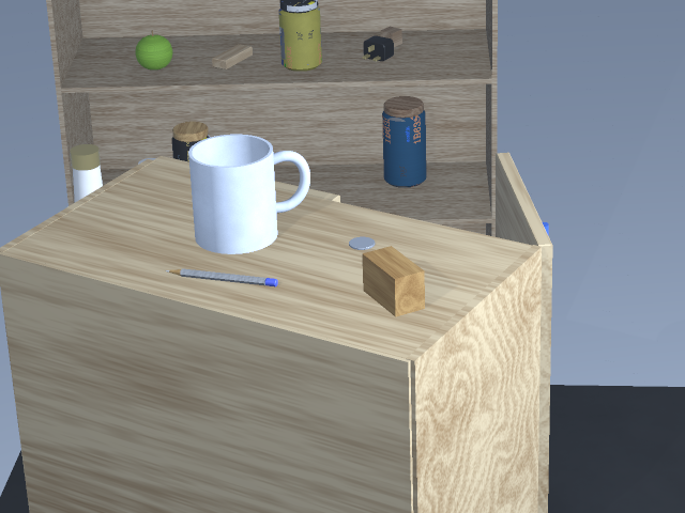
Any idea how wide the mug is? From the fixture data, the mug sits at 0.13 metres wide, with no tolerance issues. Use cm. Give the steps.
Physical size ≈ 13.0 cm, as given
There's nothing to calculate: the width is 13.0 cm.
